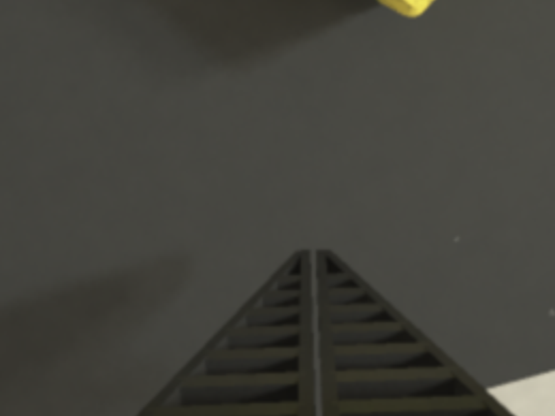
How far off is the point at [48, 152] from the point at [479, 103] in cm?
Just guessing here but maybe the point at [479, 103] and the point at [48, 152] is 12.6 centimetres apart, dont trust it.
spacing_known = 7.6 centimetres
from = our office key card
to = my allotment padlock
The Euclidean distance from the point at [479, 103] to the point at [48, 152] measures 10.9 centimetres.
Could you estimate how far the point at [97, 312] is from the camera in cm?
The camera is separated from the point at [97, 312] by 16.5 centimetres.
